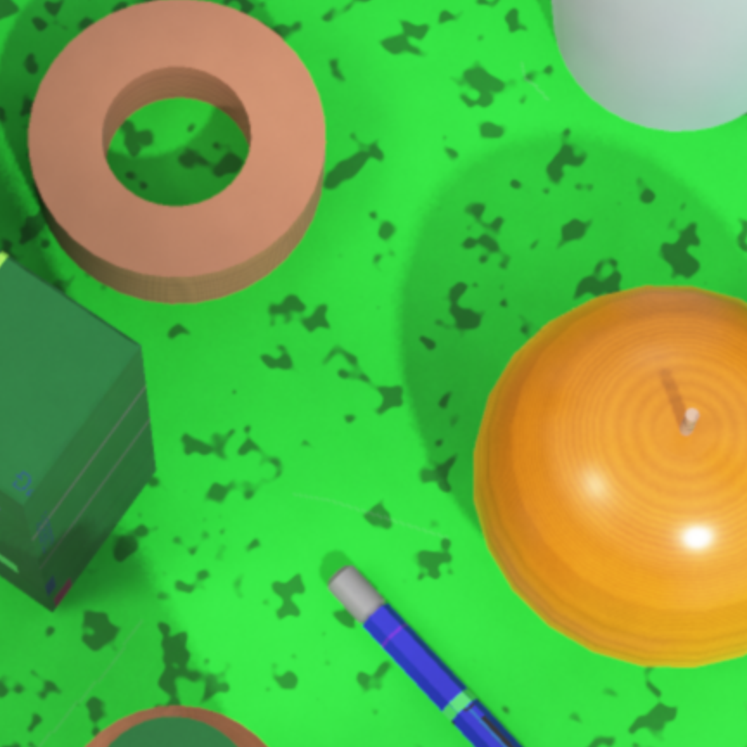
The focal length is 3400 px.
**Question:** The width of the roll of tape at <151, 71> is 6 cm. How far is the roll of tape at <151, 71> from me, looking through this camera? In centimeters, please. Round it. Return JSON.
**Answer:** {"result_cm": 70}

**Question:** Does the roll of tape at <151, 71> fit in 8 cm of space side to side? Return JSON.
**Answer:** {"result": true}

